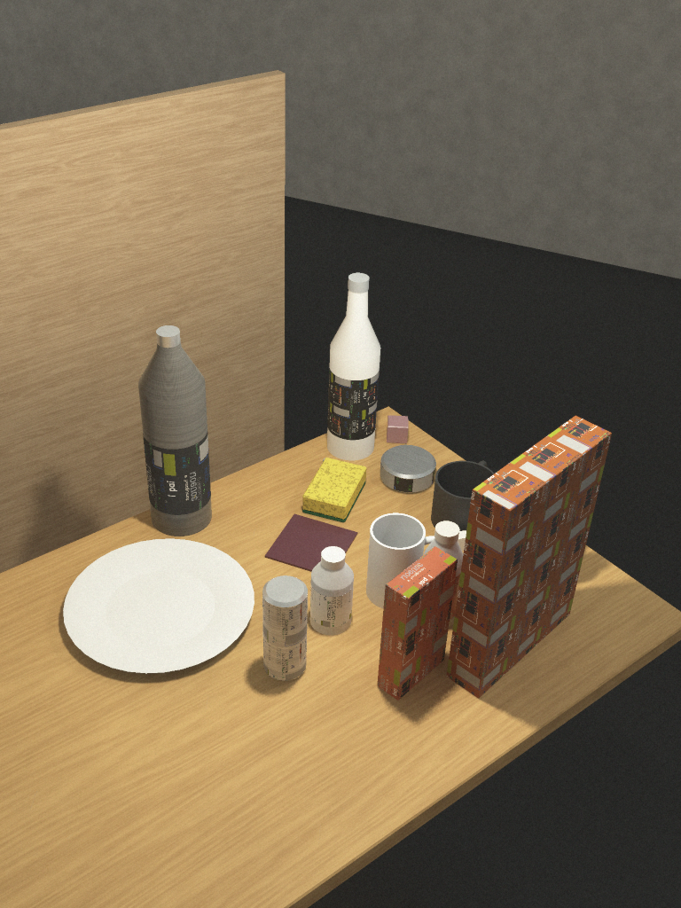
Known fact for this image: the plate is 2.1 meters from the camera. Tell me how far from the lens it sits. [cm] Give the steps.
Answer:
Distance: about 210.0 cm (as stated)
Answer: 210.0 cm
